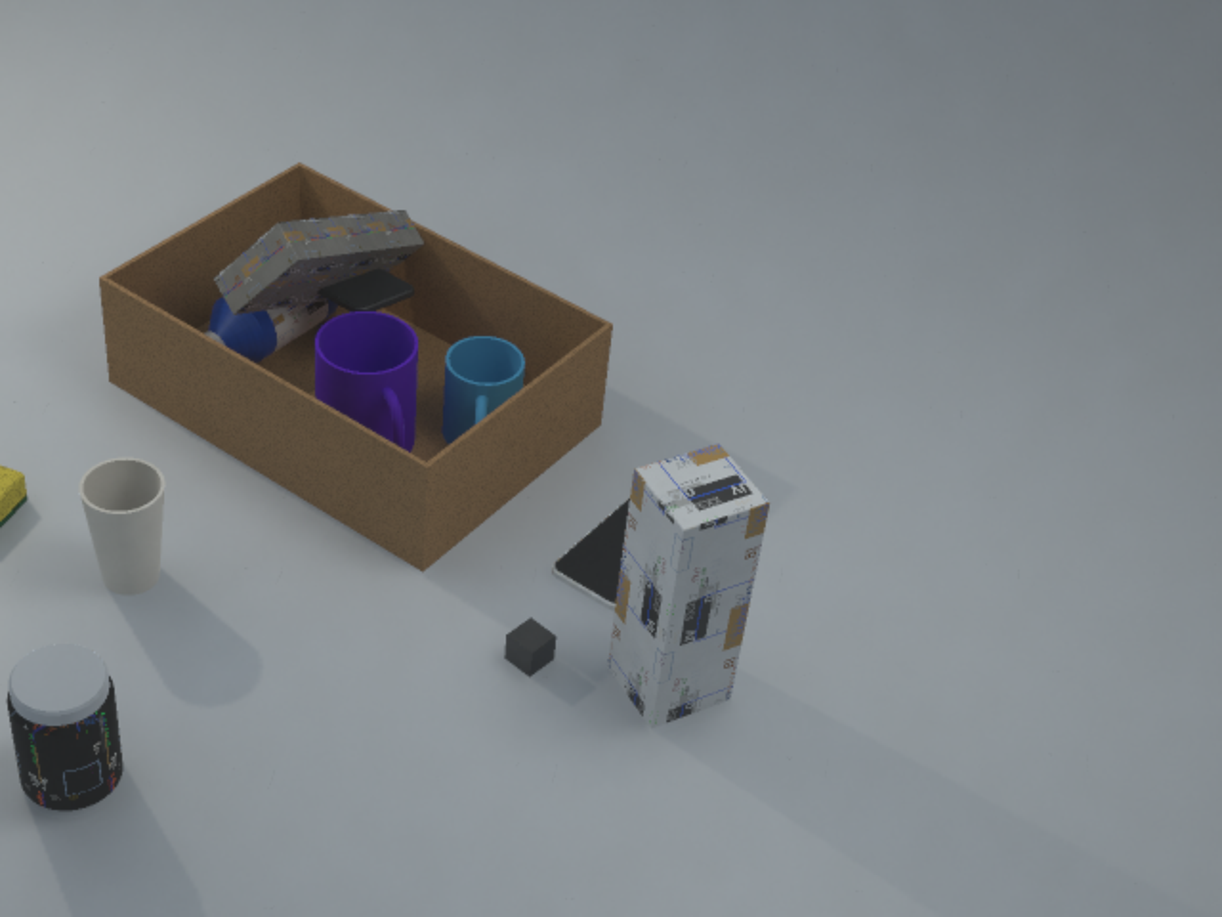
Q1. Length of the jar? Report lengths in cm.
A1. Approximately 12 centimeters

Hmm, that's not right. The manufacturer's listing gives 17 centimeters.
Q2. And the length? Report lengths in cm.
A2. 17 centimeters

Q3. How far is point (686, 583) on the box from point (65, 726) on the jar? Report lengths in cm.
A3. Approximately 63 centimeters

